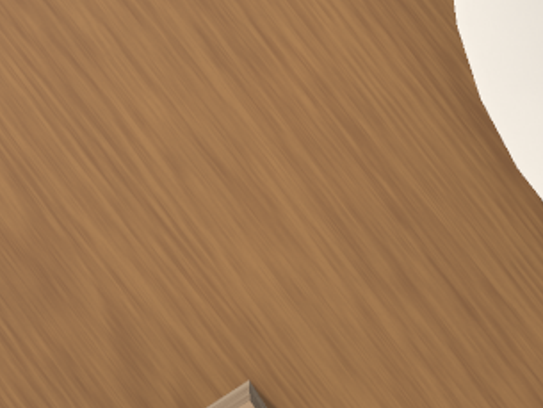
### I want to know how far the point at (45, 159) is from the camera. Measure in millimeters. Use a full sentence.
The camera is separated from the point at (45, 159) by 260 millimeters.

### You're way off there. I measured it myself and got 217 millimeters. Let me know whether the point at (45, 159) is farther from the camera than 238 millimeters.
No

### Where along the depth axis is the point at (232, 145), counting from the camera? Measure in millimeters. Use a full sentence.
The z-distance from the camera to the point at (232, 145) is 218 millimeters.

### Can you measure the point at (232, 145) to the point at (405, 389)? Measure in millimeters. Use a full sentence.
The vector from the point at (232, 145) to the point at (405, 389) has a length of 63 millimeters.

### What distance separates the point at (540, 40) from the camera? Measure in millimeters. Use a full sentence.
The z-distance from the camera to the point at (540, 40) is 210 millimeters.

